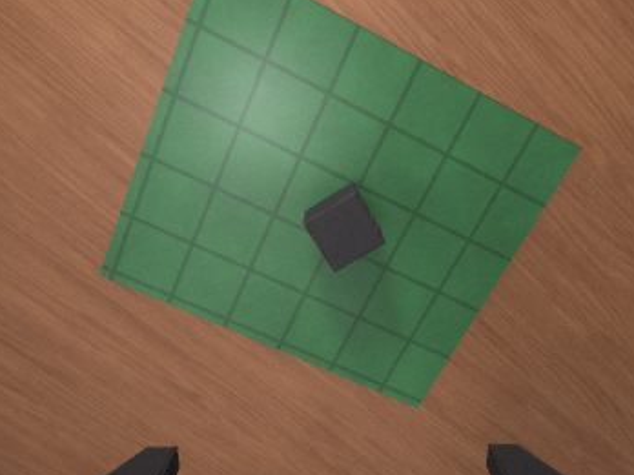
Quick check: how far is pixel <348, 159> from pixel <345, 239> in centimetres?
7.2 centimetres.

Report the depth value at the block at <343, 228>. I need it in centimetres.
42 centimetres.

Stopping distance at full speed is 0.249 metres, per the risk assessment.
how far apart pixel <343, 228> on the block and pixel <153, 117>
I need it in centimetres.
17.4 centimetres.

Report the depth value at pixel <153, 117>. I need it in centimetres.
45 centimetres.

